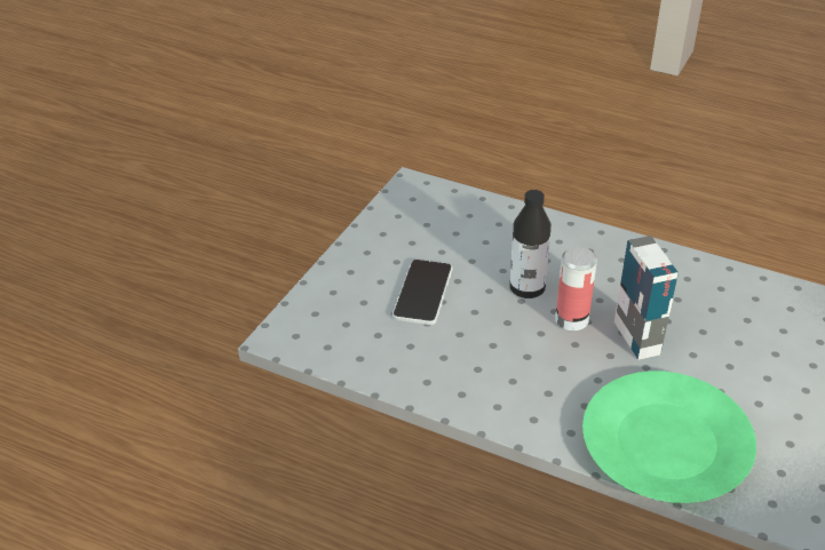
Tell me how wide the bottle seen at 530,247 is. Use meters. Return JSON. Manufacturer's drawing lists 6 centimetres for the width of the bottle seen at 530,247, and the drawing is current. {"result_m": 0.06}
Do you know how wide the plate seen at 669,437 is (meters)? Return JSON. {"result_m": 0.26}
